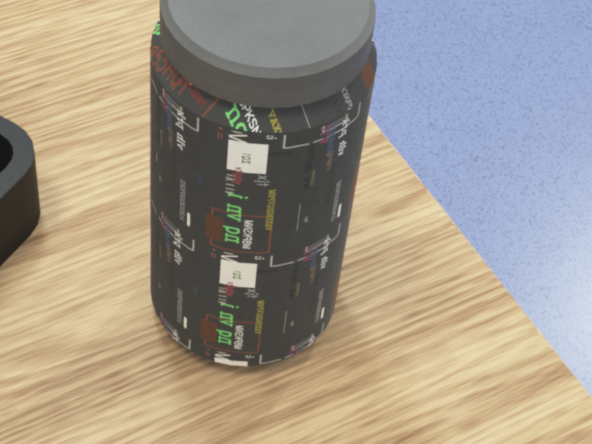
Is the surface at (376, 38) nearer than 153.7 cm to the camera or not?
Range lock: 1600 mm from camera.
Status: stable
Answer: No
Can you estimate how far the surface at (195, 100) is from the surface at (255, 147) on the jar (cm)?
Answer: 2.2
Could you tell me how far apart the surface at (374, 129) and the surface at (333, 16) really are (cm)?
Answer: 18.3
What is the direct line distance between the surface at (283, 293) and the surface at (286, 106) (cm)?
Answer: 8.8
